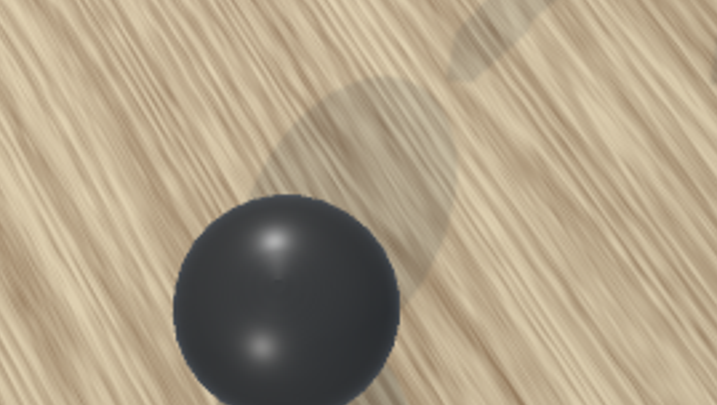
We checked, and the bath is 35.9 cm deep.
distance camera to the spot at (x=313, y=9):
30.3 cm
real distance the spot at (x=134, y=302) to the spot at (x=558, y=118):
16.1 cm
